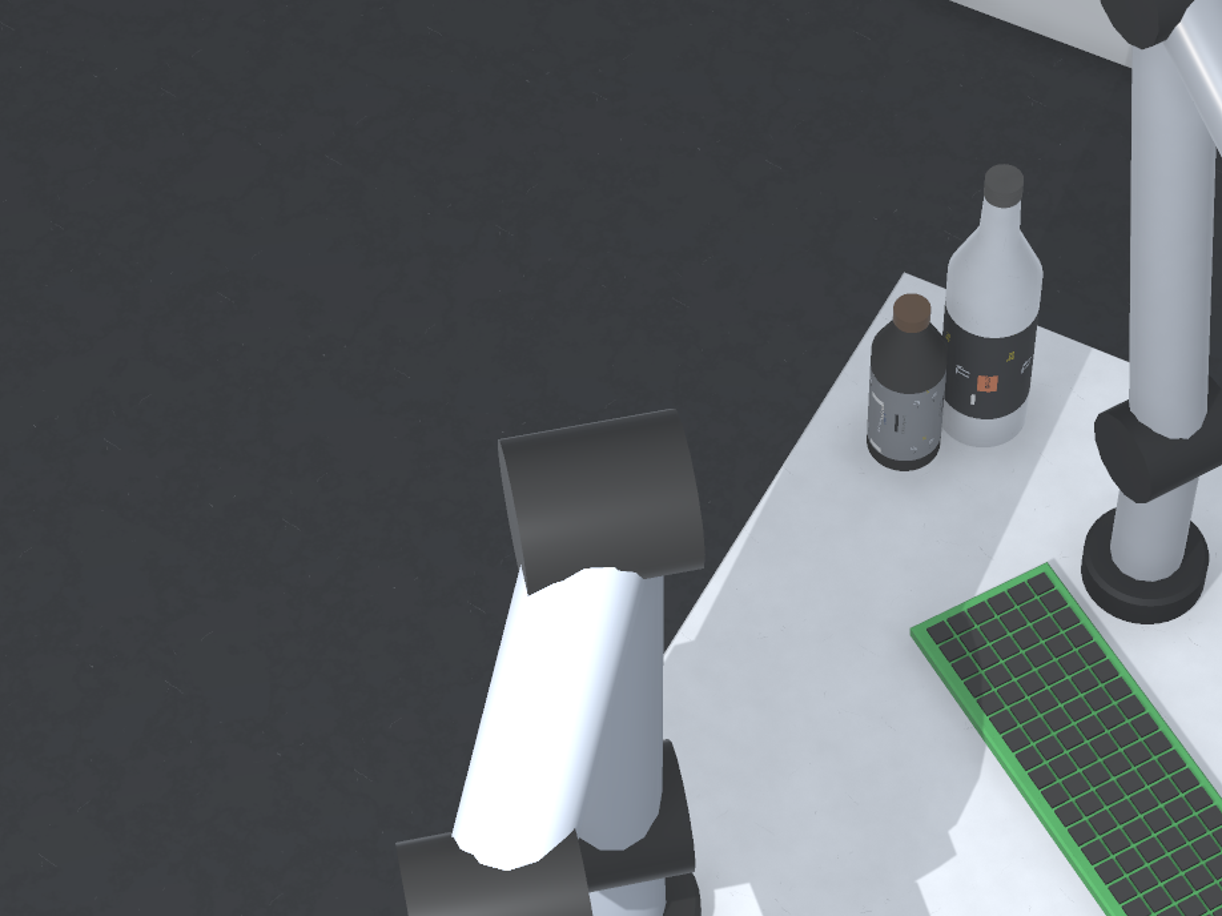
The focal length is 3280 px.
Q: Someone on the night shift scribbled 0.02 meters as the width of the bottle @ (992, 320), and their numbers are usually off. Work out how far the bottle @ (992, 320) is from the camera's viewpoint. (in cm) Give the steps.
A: Physical span ~ 7.4 cm
Edge pixels: (946, 301), (1038, 310)
Span in the image = sqrt((1038 - 946)**2 + (310 - 301)**2) = 92 px
Distance from the camera = focal length * physical span / span in the image = 3280 * 7.4 / 92 = 263.8 cm
